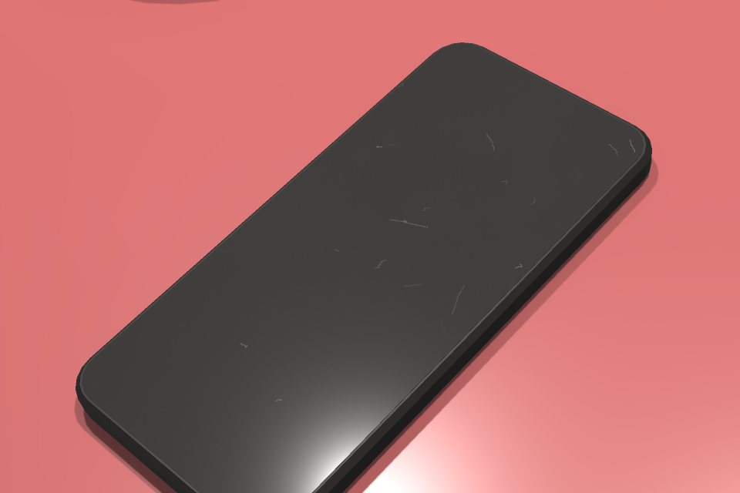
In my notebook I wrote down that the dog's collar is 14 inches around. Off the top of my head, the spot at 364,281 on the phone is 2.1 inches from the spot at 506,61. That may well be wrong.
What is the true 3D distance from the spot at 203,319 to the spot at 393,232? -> 2 inches
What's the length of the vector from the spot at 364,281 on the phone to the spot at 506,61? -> 3.1 inches
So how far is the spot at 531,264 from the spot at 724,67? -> 3.4 inches
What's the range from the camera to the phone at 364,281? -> 12.5 inches
